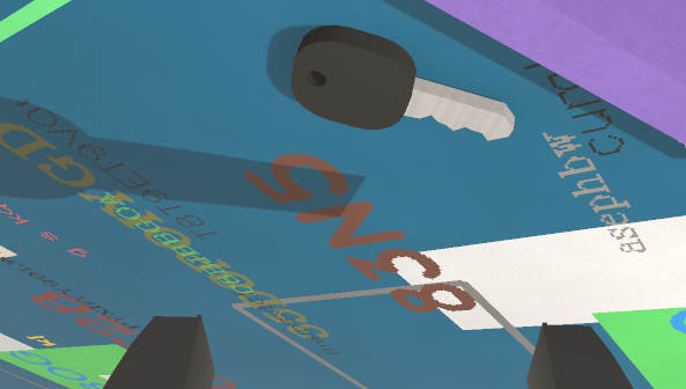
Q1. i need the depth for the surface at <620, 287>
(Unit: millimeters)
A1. 169

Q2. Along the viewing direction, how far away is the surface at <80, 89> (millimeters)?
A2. 148

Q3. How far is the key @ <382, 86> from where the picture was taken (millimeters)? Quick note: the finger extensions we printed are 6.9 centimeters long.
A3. 120

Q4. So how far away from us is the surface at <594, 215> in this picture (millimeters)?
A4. 145

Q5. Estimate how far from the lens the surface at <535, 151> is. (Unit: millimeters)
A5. 131

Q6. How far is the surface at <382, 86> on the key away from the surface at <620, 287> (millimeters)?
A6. 89

